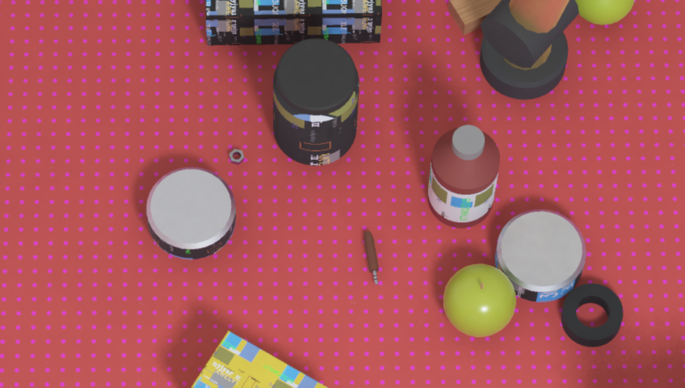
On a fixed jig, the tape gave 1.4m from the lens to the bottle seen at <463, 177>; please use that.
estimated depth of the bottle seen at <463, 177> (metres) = 1.4
